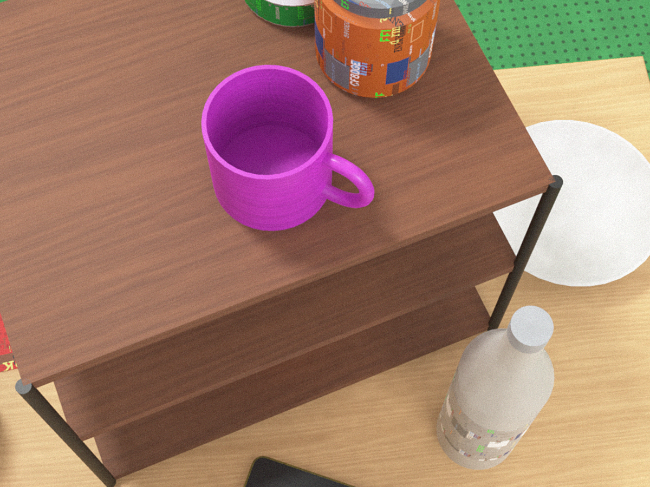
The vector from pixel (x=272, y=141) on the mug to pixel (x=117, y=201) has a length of 4.7 inches.
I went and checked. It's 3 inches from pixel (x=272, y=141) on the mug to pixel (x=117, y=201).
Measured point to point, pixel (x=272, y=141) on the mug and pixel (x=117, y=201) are 3 inches apart.
